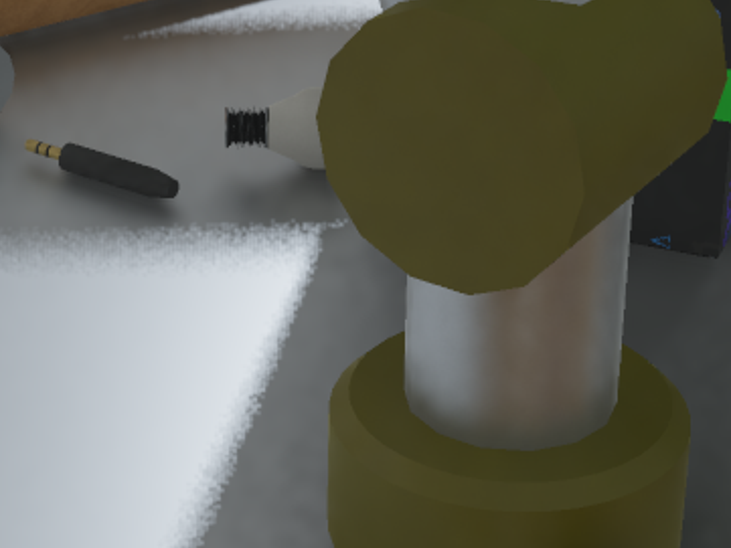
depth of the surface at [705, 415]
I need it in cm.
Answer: Around 55.3 centimeters.
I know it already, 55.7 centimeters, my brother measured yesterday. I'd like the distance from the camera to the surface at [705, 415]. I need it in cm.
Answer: The camera is 55.7 centimeters from the surface at [705, 415].
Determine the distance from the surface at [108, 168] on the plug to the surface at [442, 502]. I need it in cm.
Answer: Straight line: 21.4 centimeters.
